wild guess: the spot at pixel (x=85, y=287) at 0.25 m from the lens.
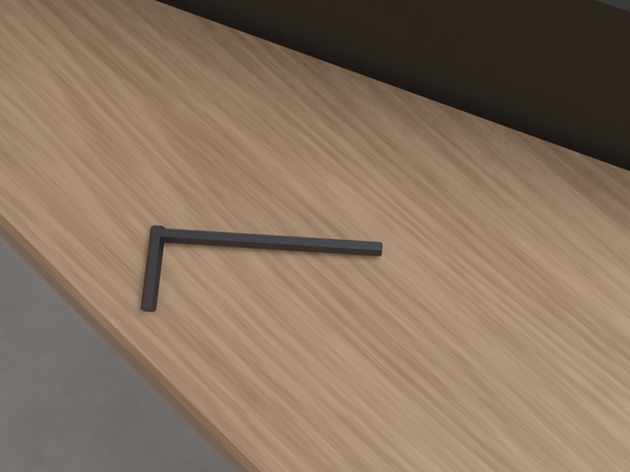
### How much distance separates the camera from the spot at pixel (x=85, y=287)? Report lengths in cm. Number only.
33

